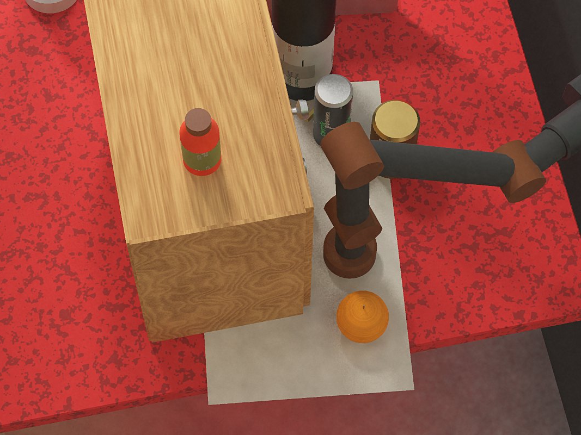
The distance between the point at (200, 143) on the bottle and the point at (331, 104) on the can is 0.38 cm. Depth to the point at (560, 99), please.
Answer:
It's 2.56 metres away.
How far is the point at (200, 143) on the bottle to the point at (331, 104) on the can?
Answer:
It looks closer to 0.38 metres, so I'd double-check that 0.38 cm.
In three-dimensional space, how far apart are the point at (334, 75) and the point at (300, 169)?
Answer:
Roughly 0.31 metres.
